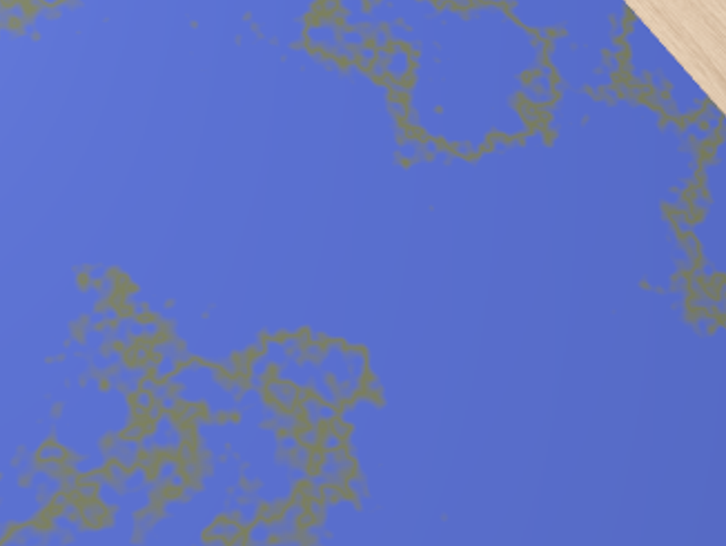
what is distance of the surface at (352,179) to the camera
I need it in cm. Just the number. 41.8
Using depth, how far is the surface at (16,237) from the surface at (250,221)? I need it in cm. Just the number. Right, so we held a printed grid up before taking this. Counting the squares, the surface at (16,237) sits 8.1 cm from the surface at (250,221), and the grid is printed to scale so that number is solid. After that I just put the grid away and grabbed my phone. 8.1
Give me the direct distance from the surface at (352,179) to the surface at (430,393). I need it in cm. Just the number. 8.4
